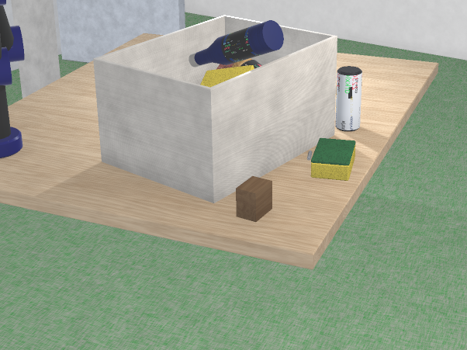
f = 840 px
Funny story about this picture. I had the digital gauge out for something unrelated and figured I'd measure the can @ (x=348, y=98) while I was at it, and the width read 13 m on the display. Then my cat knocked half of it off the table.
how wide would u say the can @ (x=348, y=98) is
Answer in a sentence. I think there's been a mix-up: it looks like 0.05 m, not 13 m.
